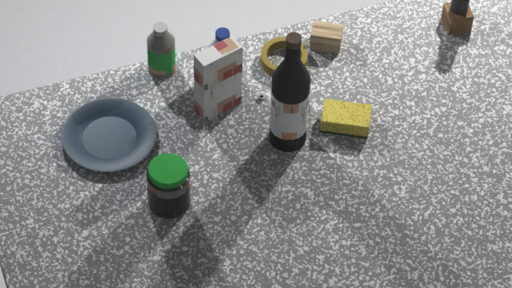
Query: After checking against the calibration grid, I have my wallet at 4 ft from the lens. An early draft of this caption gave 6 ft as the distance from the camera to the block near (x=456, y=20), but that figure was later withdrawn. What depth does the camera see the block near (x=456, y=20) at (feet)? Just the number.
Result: 10.1
